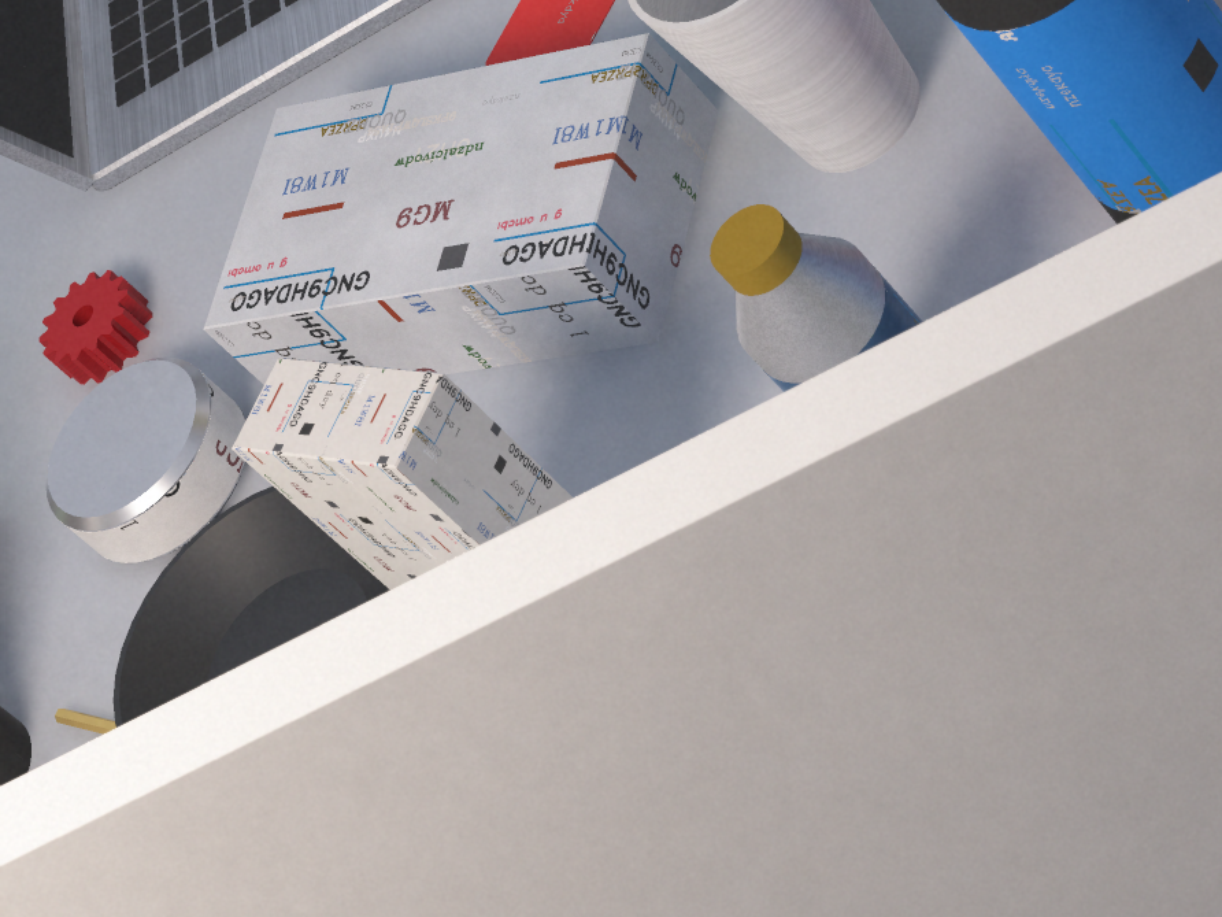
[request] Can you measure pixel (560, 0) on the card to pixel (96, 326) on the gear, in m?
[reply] Approximately 0.25 metres.
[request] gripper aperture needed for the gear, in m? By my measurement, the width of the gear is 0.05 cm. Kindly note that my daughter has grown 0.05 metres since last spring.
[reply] Roughly 0.05 metres. The 0.05 cm figure must have the wrong number or unit.
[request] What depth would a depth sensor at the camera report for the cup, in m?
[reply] Approximately 1.56 metres.
